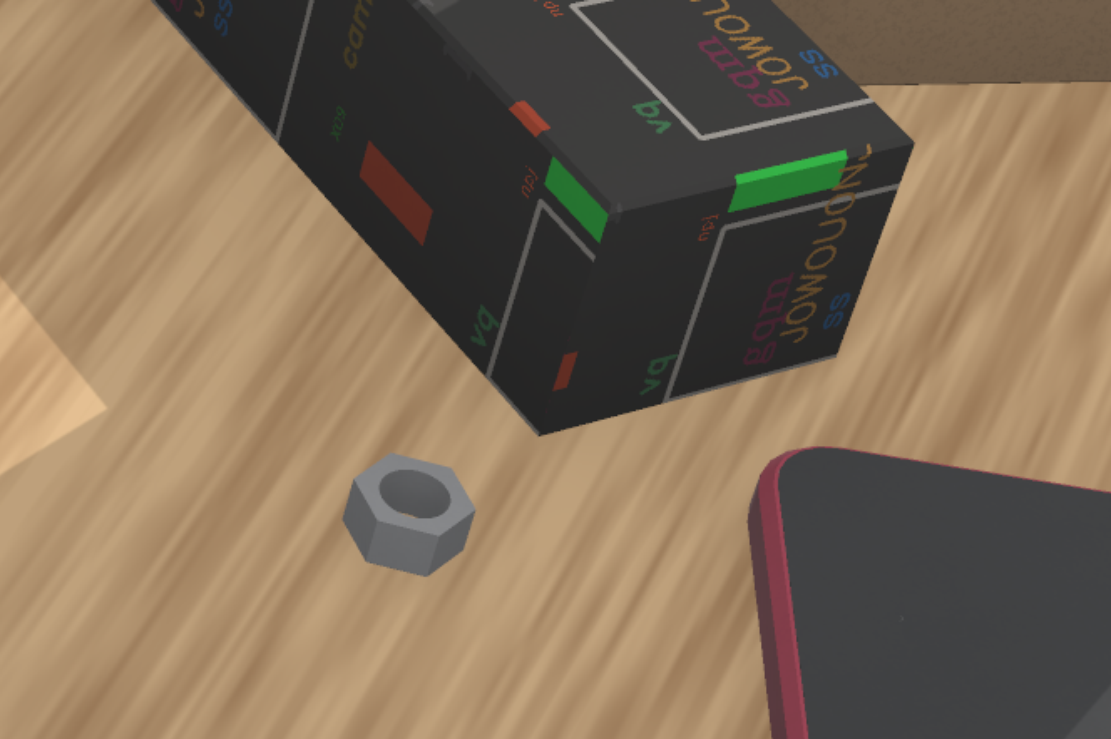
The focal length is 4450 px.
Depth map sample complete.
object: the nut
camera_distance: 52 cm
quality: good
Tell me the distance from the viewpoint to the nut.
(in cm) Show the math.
Depth = 52.0 cm (from the question)
No estimate is needed, so the answer is 52.0 cm.
